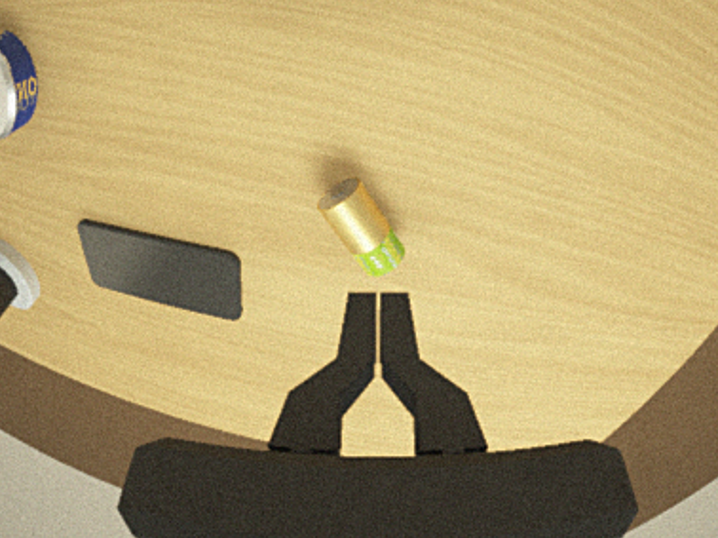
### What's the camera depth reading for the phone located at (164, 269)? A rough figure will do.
33 centimeters.

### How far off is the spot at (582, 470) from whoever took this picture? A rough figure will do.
Roughly 7 centimeters from the viewpoint.

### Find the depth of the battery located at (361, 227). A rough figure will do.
The battery located at (361, 227) sits about 26 centimeters away.

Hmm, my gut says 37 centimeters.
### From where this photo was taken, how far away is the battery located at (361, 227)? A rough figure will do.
Estimated at 26 centimeters.

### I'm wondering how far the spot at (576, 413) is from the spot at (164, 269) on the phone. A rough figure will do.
Around 48 centimeters.

